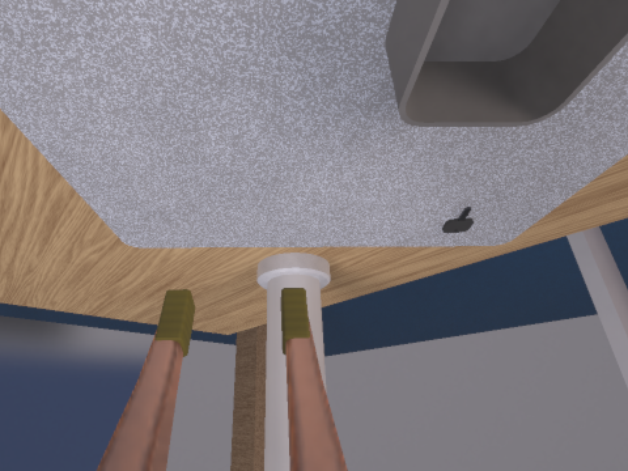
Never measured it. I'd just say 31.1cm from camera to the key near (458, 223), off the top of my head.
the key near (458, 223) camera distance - 35.5cm
